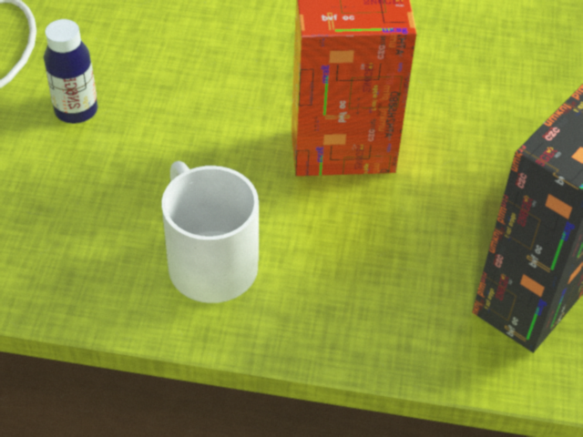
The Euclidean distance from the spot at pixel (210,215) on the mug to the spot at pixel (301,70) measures 150 mm.
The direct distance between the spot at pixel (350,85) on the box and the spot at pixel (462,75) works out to 222 mm.
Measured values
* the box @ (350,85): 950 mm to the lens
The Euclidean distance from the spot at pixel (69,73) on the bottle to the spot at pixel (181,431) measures 790 mm.
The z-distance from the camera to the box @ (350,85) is 950 mm.
